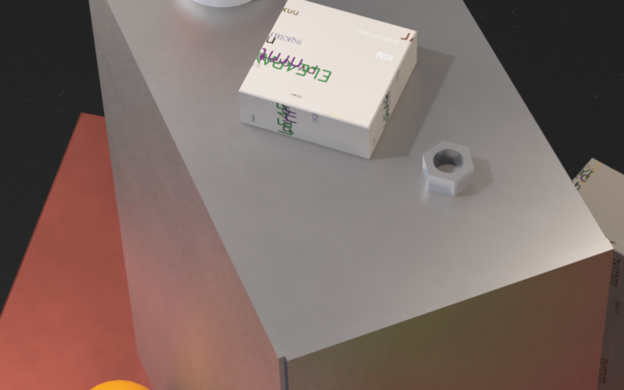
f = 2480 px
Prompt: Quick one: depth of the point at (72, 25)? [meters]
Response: I'd say 3 metres.

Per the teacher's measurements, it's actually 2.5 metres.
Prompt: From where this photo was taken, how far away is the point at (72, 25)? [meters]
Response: From what you told me, 2.5 metres.

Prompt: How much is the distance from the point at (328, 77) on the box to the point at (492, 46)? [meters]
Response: It comes to 1.33 metres.

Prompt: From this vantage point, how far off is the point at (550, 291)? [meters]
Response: Depth: 1.12 metres.

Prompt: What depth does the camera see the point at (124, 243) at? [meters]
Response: 1.42 metres.

